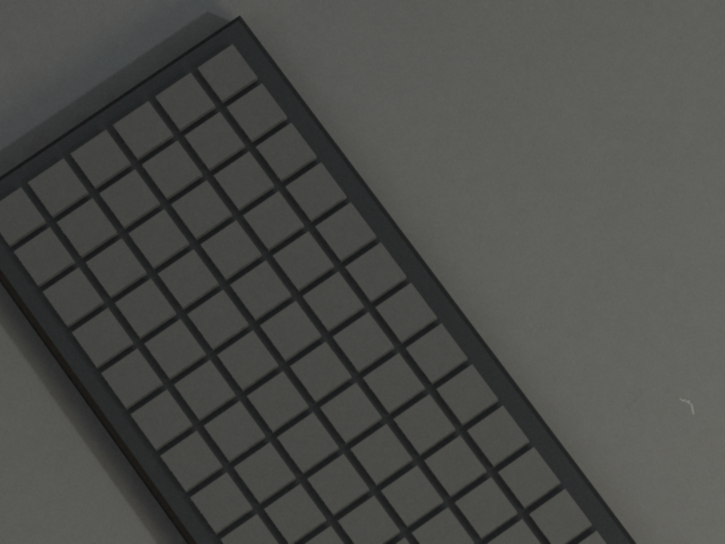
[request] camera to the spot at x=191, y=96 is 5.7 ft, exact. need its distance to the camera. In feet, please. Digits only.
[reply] 5.7
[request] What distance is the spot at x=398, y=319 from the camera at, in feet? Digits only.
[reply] 5.6
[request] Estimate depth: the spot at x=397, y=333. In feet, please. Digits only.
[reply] 5.6
